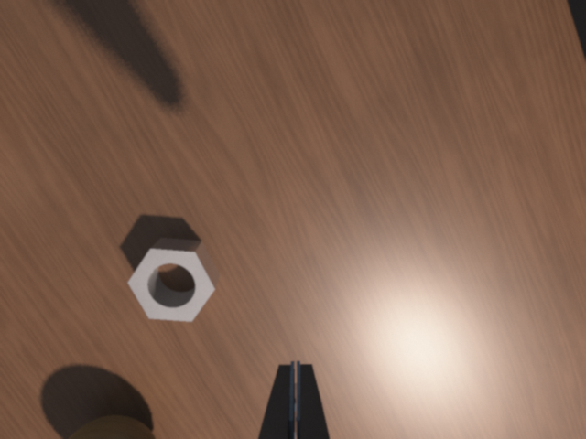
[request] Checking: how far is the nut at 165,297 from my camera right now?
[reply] 232 mm
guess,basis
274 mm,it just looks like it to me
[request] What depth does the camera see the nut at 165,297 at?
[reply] 232 mm
